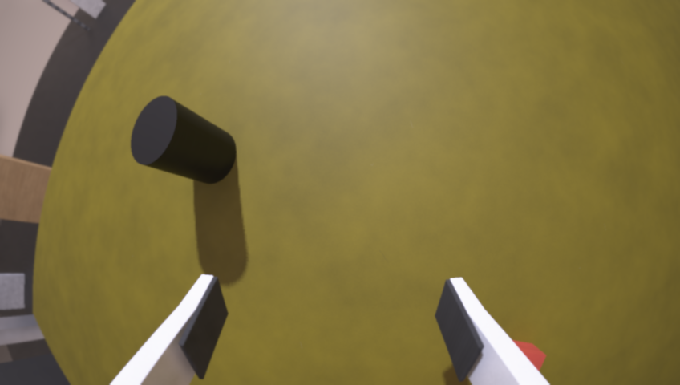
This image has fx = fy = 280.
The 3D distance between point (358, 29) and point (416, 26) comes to 48 mm.
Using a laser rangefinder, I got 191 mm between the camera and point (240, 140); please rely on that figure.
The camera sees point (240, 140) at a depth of 191 mm.
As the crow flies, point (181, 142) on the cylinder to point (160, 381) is 120 mm.
